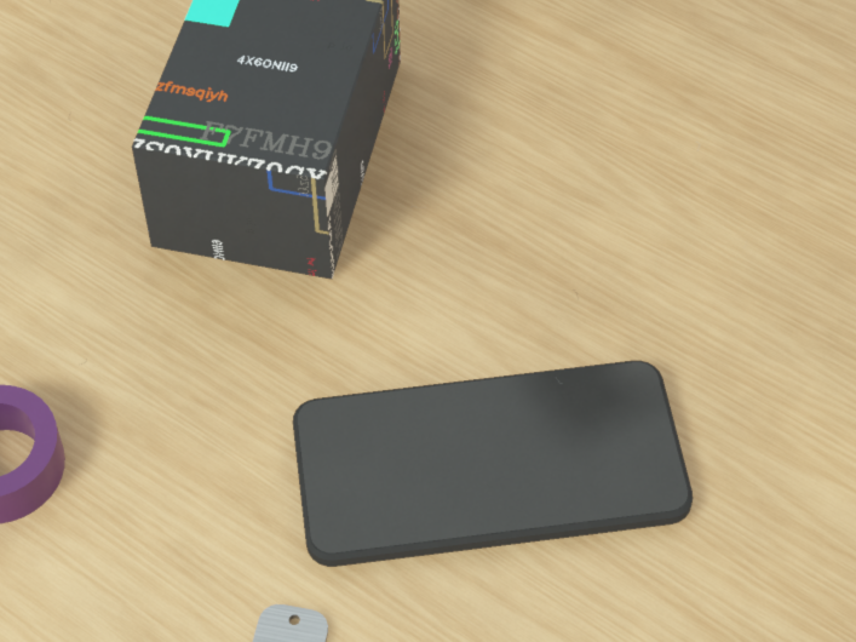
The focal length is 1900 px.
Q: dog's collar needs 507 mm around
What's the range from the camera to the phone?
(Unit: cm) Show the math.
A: Actual size ≈ 14.1 cm
Edge pixels: (300, 485), (678, 438)
Apparent size = √((678 - 300)² + (485 - 438)²) = 381 px
Depth = focal length · actual size / apparent size = 1900 · 14.1 / 381 = 70.3 cm
